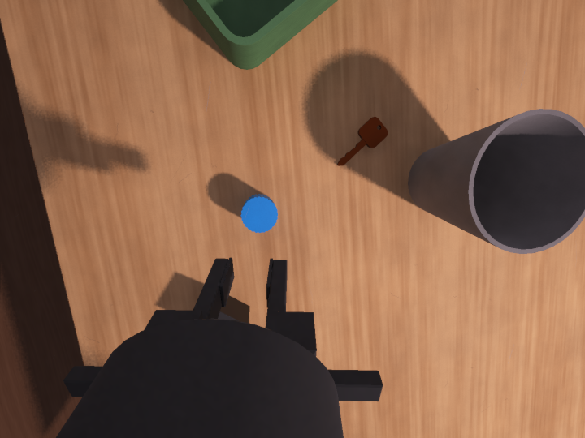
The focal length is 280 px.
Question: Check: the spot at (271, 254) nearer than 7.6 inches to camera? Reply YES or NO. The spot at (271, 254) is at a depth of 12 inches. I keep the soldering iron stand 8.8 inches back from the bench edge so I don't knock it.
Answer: NO

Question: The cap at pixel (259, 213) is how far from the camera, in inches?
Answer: 10.2 inches

